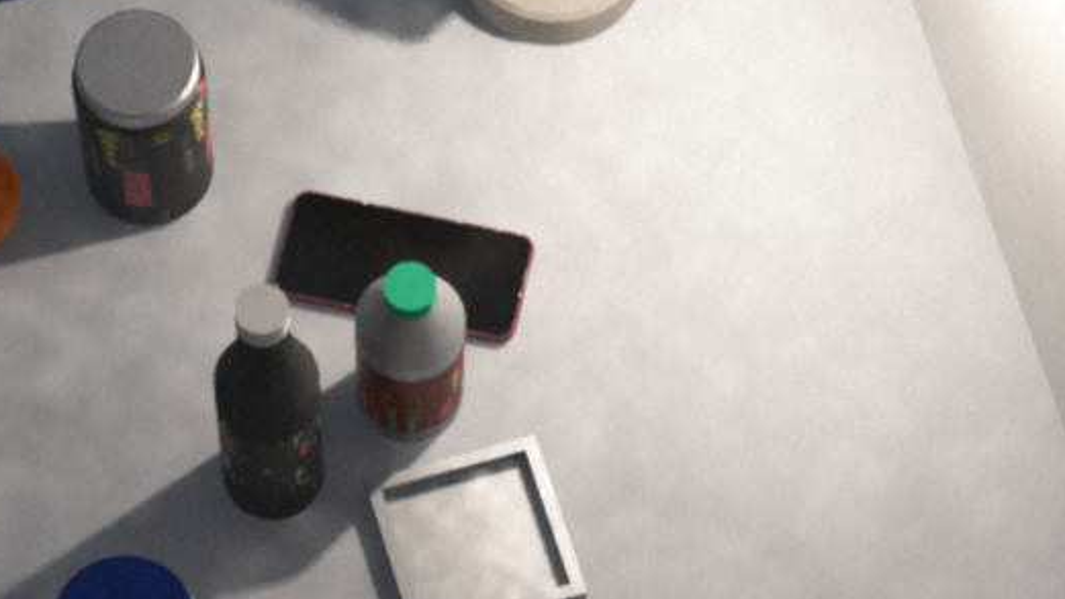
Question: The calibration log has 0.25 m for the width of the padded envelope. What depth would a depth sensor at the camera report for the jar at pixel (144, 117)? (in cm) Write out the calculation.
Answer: True size ≈ 7.5 cm
Opposite edges: (79, 123), (207, 111)
Size in pixels = sqrt((207 - 79)^2 + (123 - 111)^2) = 129 px
Focal length ≈ 4080 px
Distance from the camera = focal length * true size / size in pixels = 4080 * 7.5 / 129 = 237.2 cm
